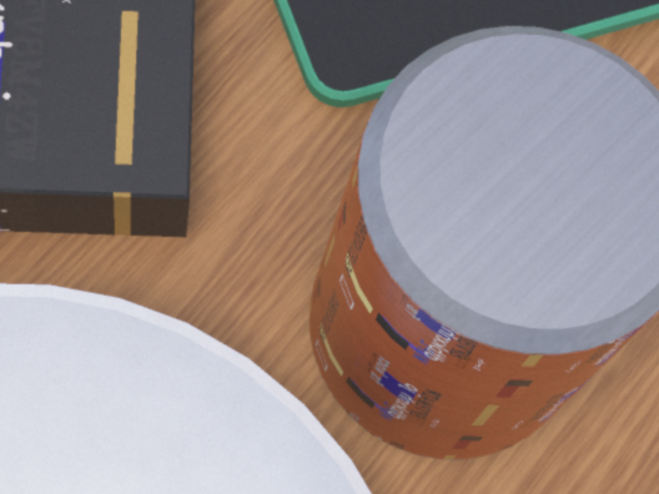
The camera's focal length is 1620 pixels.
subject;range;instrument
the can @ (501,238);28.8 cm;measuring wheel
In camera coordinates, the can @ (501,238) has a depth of 28.8 cm.
